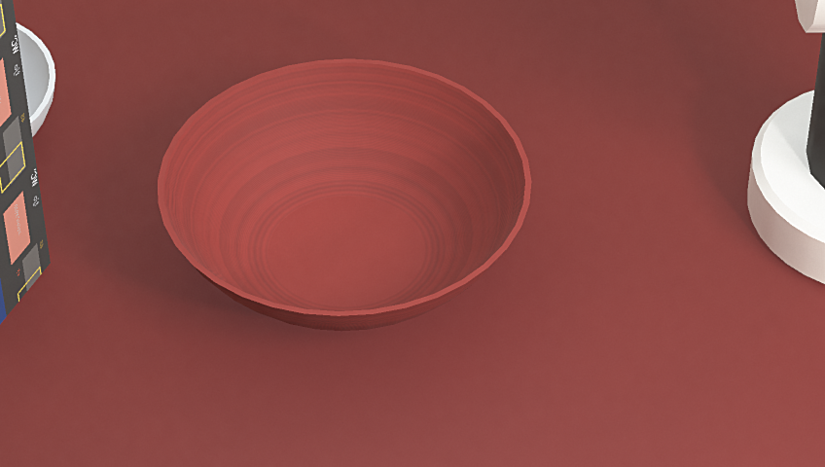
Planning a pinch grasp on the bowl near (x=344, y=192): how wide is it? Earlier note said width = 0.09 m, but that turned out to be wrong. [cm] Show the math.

Depth ≈ 127.0 cm
Edges: (158, 194), (529, 194)
Size in pixels = 529 − 158 = 371 px
Focal length ≈ 2590 px
Physical size = depth × size in pixels / focal length = 127.0 × 371 / 2590 = 18.2 cm
